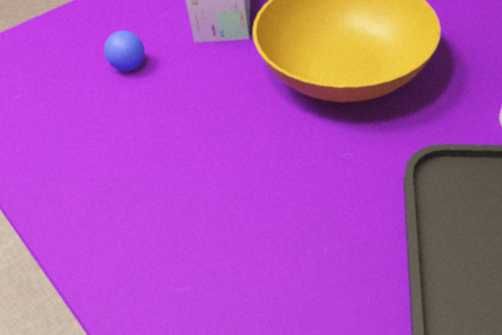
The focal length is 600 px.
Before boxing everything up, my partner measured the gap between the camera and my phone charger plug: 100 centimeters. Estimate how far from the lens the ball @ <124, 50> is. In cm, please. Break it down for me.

Actual size ≈ 3.8 cm
Edge pixels: (110, 36), (138, 64)
Size in pixels = sqrt((138 - 110)^2 + (64 - 36)^2) = 40 px
Distance from the camera = focal length * actual size / size in pixels = 600 * 3.8 / 40 = 57.0 cm
